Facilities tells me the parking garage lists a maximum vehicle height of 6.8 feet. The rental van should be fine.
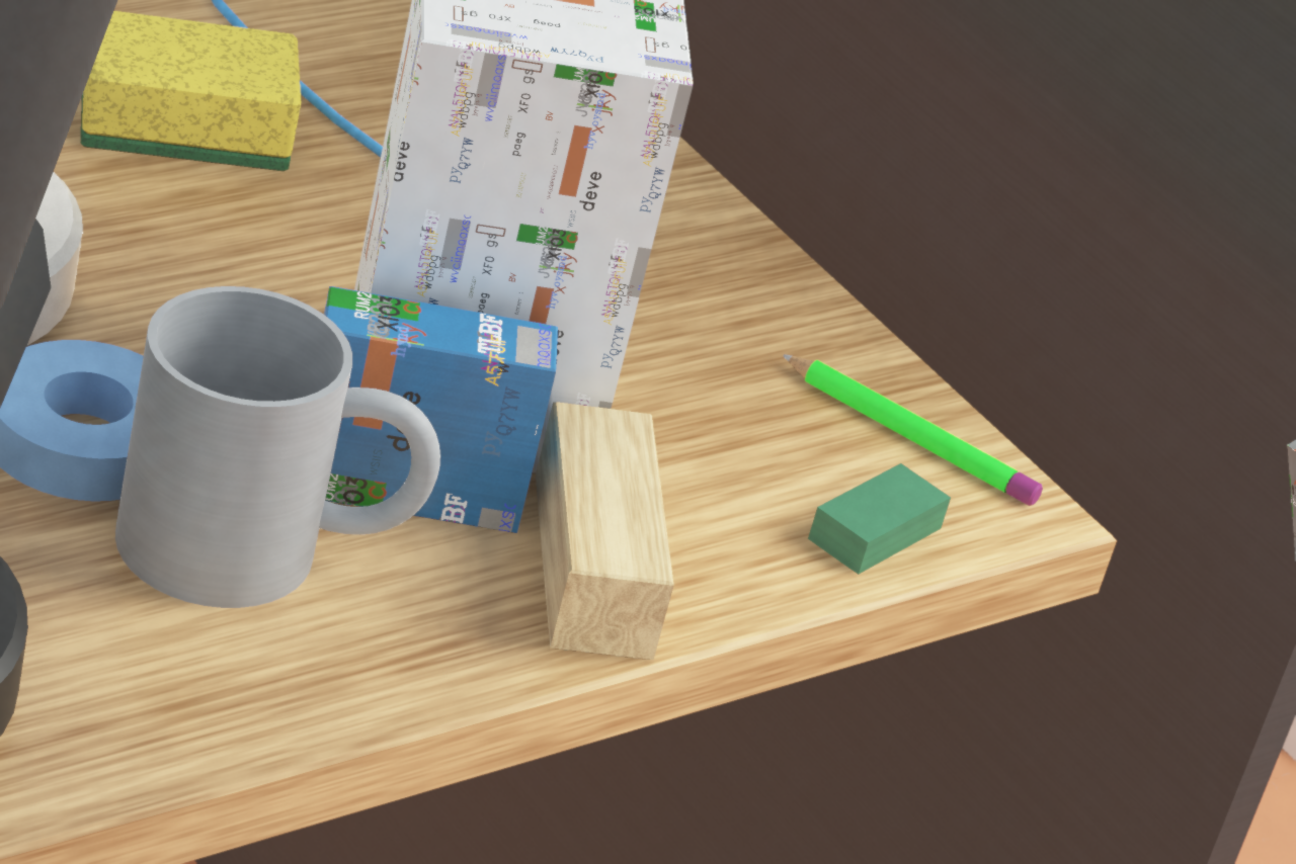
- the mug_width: 0.3 feet
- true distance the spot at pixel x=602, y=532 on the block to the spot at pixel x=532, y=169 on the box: 0.4 feet
